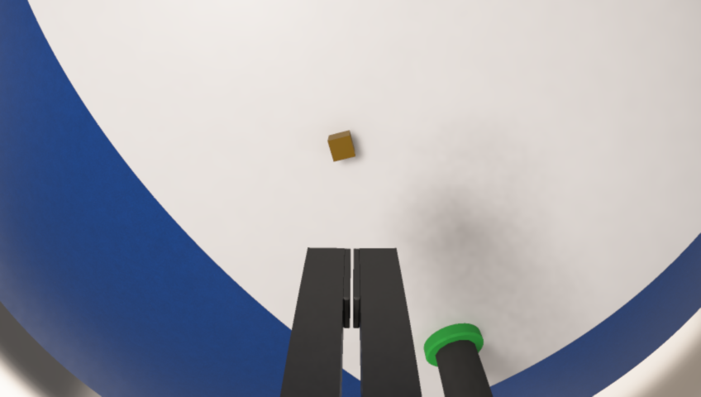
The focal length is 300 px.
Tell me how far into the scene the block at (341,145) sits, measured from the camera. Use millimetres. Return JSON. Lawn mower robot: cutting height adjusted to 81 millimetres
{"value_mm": 253}
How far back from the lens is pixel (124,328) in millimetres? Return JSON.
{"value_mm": 1572}
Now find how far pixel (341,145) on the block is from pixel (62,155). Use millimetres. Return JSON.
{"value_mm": 1625}
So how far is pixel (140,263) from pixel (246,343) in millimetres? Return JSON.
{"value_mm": 747}
